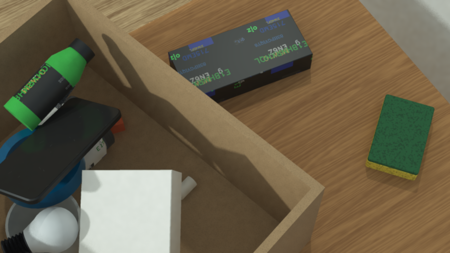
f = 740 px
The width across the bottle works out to 4.2 centimetres.
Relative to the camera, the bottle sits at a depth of 83.7 centimetres.
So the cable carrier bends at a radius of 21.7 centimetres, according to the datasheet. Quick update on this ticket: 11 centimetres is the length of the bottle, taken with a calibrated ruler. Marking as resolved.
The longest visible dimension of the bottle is 11 centimetres.
